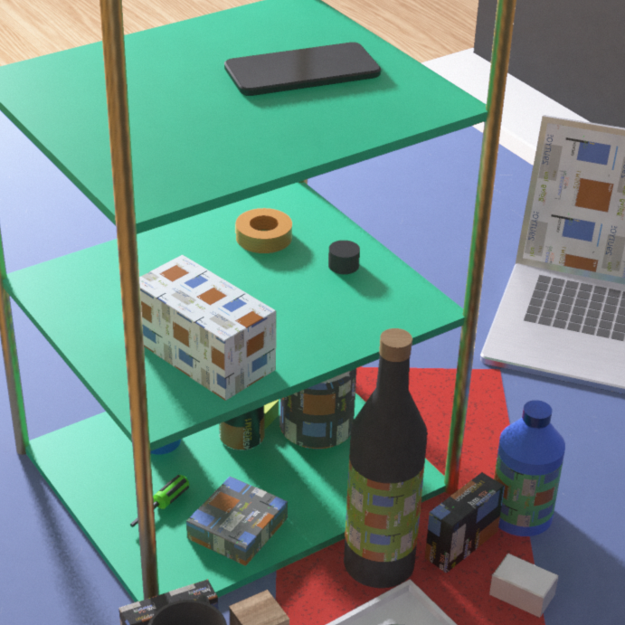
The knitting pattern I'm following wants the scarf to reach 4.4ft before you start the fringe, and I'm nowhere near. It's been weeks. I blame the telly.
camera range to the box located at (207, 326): 4.2ft
